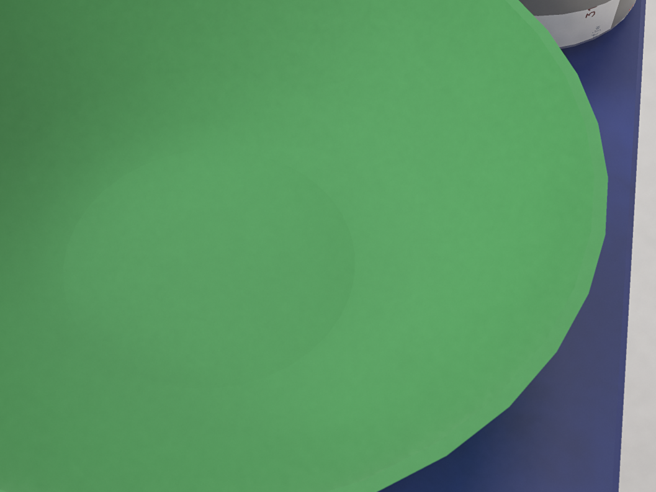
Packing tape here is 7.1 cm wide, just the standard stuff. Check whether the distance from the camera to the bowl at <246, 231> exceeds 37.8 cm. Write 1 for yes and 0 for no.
0
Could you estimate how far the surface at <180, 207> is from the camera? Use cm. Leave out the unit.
28.2
